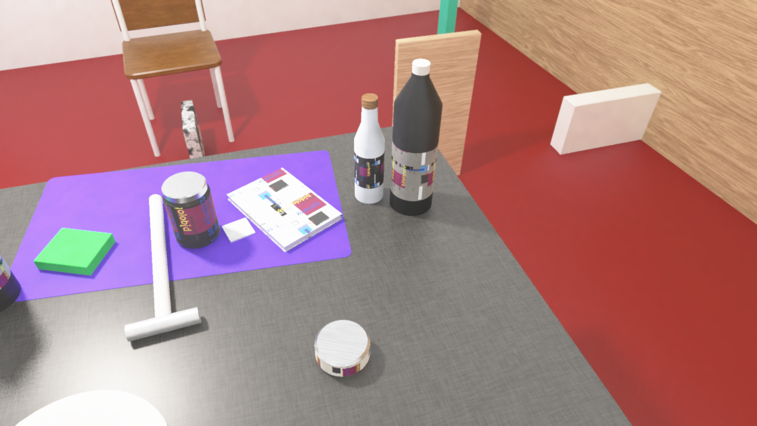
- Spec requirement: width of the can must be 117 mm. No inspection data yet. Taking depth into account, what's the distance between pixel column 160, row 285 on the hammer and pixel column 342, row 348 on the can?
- around 338 mm
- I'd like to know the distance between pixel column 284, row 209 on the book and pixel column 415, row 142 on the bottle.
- around 300 mm
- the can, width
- around 83 mm
